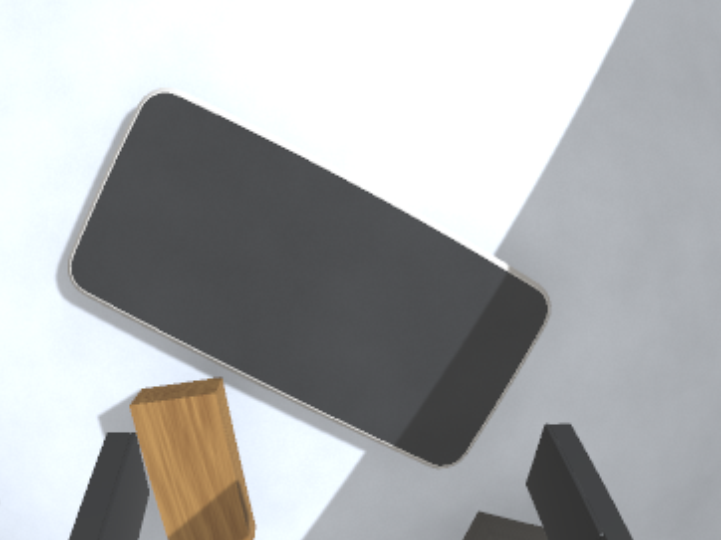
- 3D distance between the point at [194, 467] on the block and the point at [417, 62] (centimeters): 14.6
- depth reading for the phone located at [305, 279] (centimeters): 17.5
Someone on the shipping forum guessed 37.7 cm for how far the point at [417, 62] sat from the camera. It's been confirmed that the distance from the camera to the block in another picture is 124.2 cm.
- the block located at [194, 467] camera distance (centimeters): 17.2
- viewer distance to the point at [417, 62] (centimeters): 17.8
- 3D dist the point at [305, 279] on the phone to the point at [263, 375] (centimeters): 3.3
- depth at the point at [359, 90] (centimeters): 17.7
